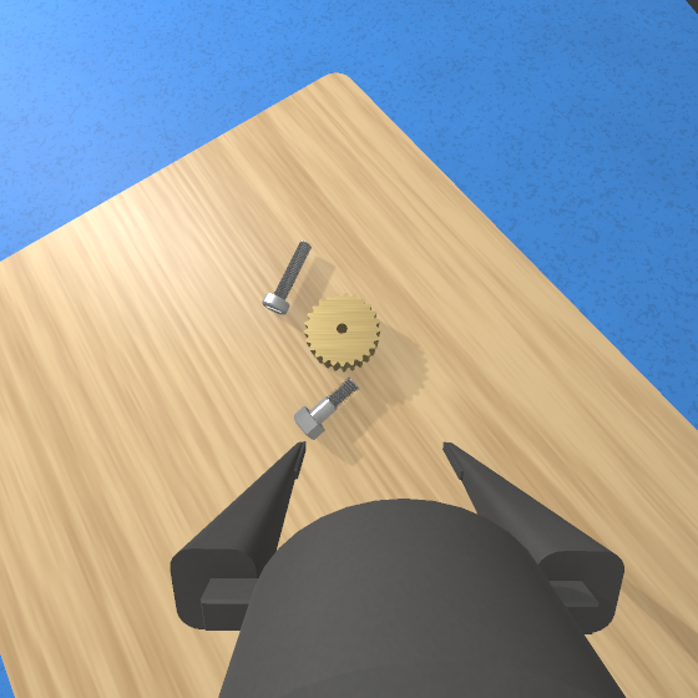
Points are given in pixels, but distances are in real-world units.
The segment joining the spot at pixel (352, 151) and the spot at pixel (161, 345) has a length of 8.9 inches.
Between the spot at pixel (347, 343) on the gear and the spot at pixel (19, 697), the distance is 11.2 inches.
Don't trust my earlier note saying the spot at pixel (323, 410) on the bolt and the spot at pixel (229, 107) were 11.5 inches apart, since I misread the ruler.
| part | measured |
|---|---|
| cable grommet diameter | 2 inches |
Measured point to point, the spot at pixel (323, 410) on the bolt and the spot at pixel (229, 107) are 11.6 inches apart.
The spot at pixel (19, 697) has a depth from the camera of 6.9 inches.
